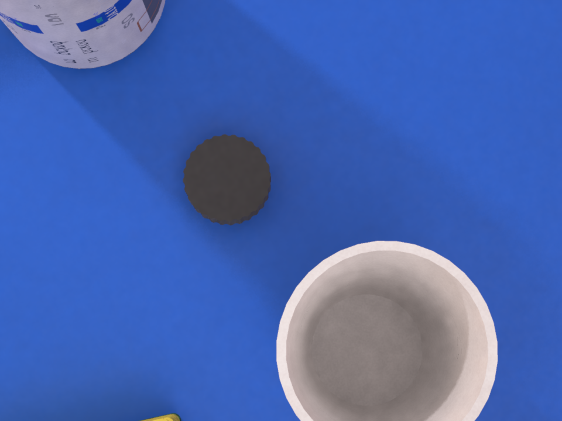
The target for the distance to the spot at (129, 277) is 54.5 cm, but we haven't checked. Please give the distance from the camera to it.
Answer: 47.7 cm
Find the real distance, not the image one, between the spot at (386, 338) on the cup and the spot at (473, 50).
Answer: 12 cm
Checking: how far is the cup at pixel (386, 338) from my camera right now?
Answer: 47 cm
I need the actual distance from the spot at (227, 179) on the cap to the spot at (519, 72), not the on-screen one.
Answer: 12.4 cm
